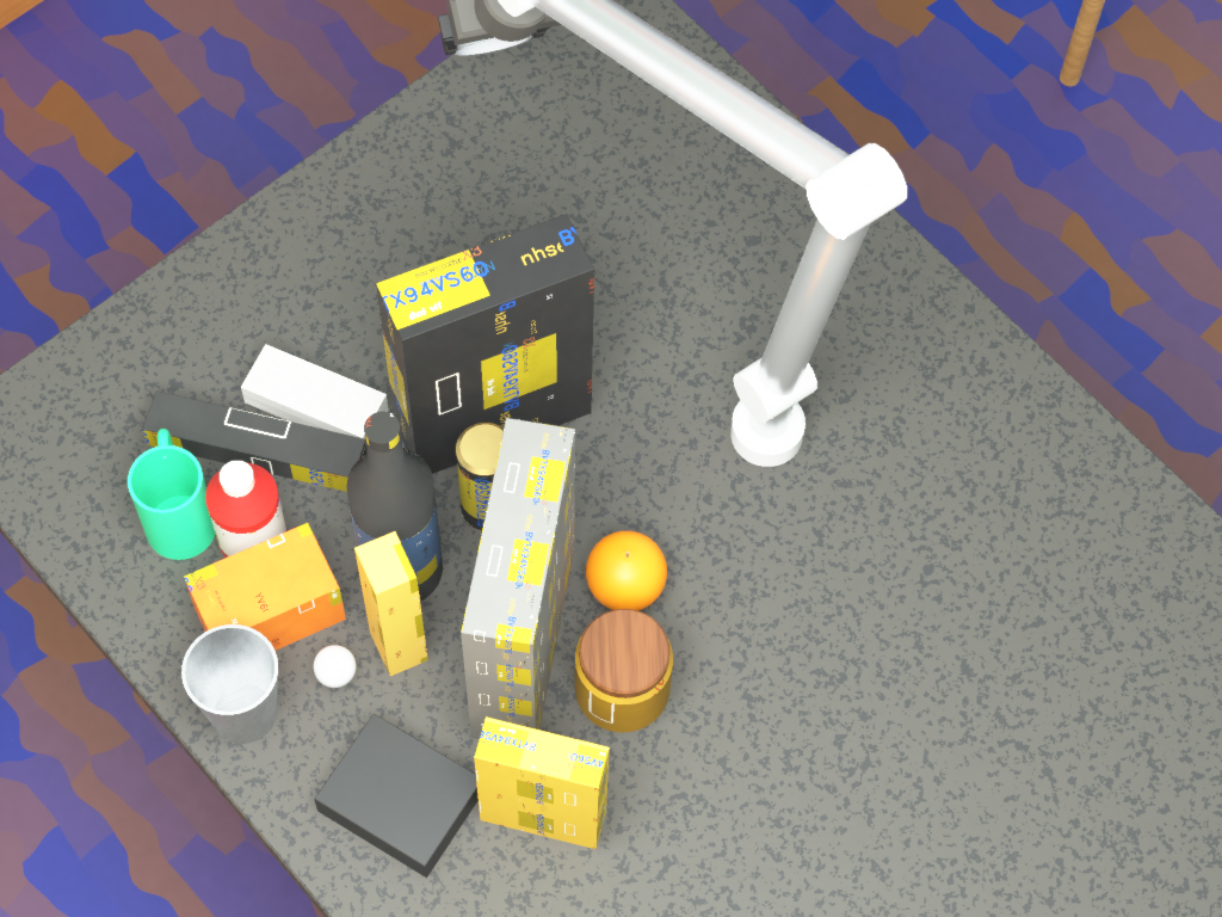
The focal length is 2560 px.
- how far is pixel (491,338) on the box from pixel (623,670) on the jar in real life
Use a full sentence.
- Measured point to point, pixel (623,670) on the jar and pixel (491,338) on the box are 1 foot apart.
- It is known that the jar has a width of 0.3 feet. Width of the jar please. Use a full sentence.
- The physical width of the jar comes out to 0.3 feet.
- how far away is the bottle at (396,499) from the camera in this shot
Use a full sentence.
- The range from the camera to the bottle at (396,499) is 7.8 feet.
